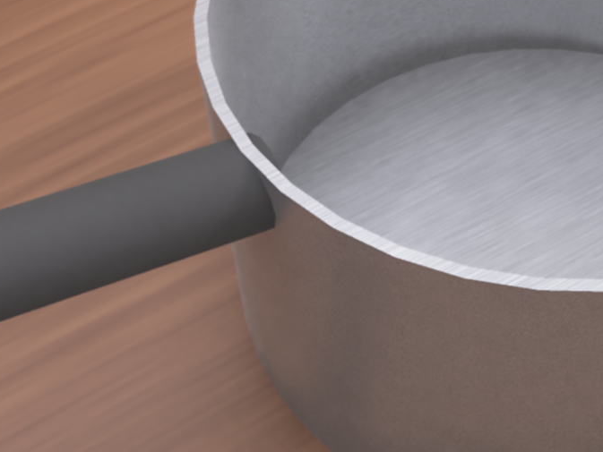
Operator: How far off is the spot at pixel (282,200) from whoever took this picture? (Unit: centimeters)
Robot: ~34.5 cm
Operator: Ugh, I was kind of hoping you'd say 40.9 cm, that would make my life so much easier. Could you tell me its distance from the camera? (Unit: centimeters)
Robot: ~34.5 cm
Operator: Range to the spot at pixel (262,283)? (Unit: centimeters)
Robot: ~38.6 cm
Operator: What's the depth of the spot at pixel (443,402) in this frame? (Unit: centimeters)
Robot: ~36.3 cm
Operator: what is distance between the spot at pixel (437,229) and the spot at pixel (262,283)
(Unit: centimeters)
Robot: ~8.2 cm
